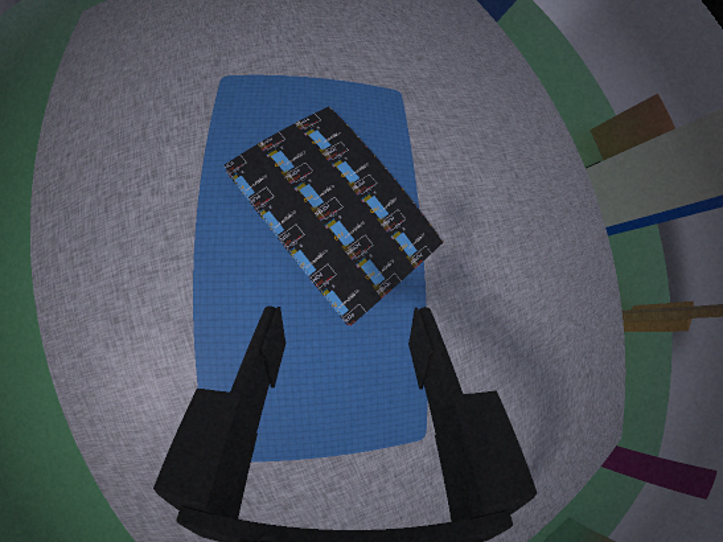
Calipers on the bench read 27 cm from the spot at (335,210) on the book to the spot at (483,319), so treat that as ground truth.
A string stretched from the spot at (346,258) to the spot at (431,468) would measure 34 cm.
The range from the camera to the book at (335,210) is 34 cm.
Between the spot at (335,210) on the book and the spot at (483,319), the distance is 27 cm.
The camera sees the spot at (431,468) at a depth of 35 cm.
